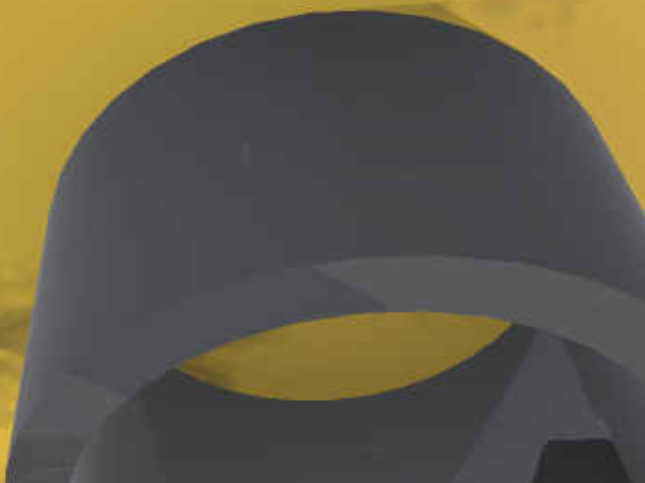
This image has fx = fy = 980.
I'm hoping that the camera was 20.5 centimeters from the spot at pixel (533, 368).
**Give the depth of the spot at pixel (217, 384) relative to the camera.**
Estimated at 18.4 centimeters.

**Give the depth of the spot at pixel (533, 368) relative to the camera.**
Roughly 17.1 centimeters.

